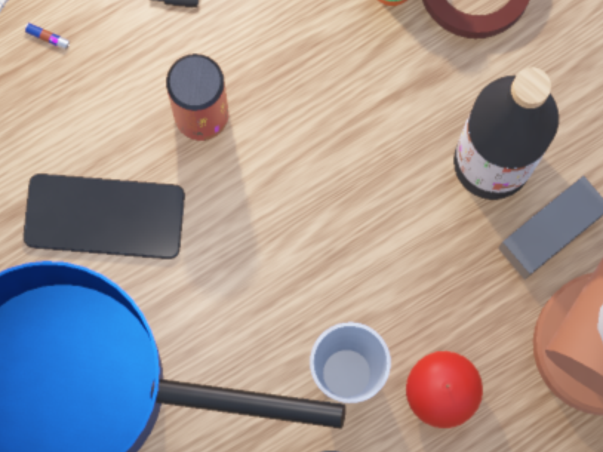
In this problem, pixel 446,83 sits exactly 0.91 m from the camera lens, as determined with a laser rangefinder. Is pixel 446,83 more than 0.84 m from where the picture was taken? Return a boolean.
True
